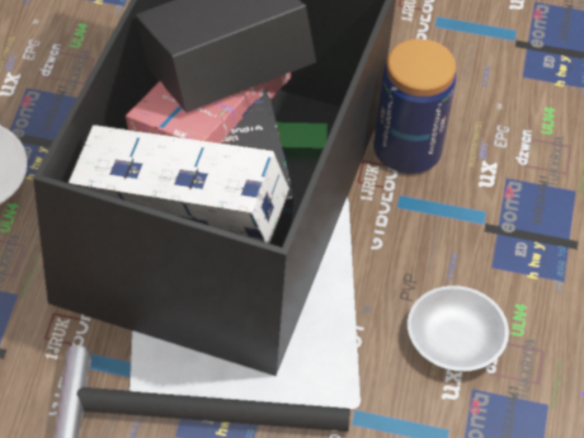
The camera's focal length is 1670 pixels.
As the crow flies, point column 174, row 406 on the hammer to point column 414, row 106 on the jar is 0.42 m.
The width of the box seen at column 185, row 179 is 0.08 m.
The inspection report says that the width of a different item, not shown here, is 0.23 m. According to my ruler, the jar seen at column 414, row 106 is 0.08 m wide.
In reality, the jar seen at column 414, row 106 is 0.08 m wide.
